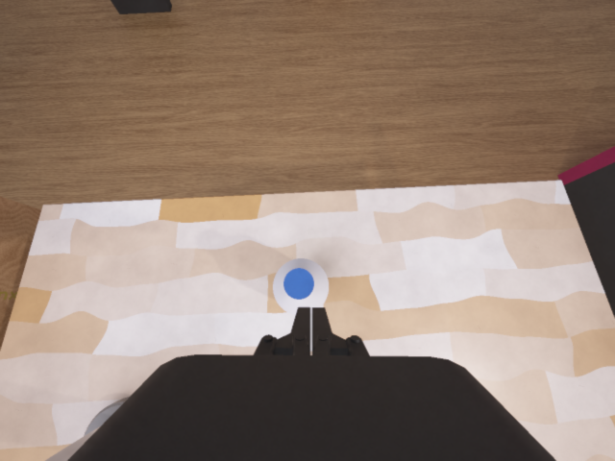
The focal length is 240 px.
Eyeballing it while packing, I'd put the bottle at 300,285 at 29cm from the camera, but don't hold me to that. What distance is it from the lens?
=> 23cm
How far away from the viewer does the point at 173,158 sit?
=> 123cm
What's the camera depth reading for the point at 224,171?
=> 120cm
